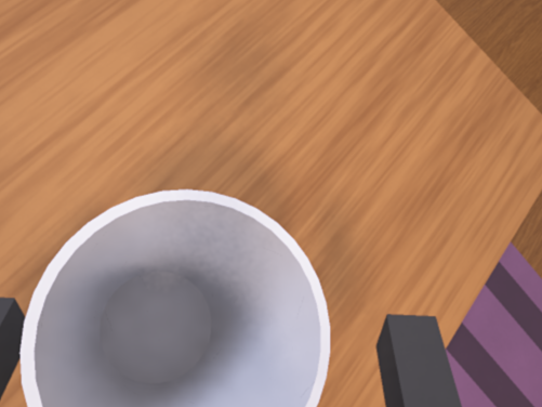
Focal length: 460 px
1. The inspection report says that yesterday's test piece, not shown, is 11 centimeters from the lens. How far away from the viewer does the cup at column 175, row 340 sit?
22.1 centimeters
